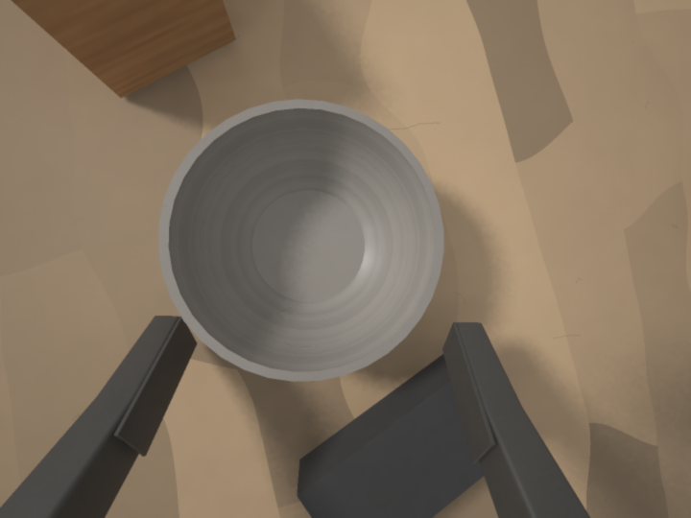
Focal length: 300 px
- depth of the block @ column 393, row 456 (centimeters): 10.9
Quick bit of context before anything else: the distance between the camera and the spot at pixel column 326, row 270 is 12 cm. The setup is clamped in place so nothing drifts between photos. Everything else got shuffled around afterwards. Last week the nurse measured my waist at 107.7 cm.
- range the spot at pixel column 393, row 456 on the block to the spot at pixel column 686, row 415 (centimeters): 14.8
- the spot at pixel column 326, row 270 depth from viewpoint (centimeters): 12
